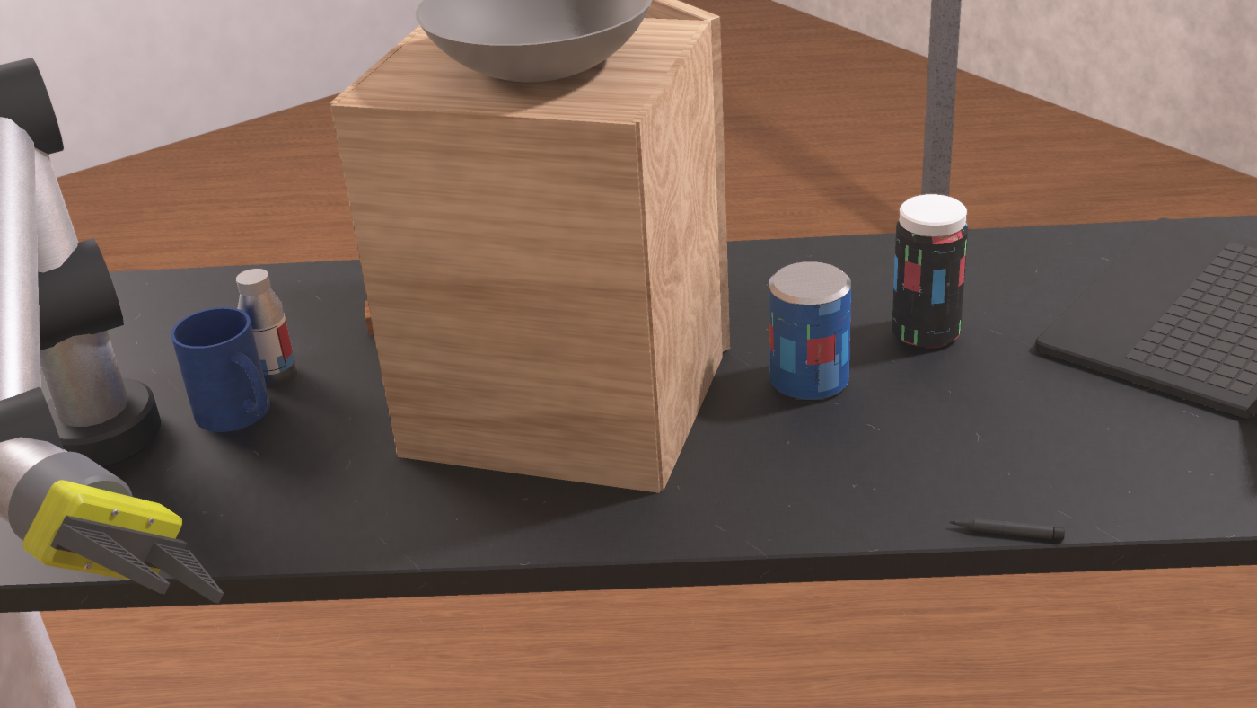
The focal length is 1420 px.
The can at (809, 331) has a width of 0.072 m.
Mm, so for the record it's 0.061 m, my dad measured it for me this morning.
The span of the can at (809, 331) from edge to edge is 0.061 m.
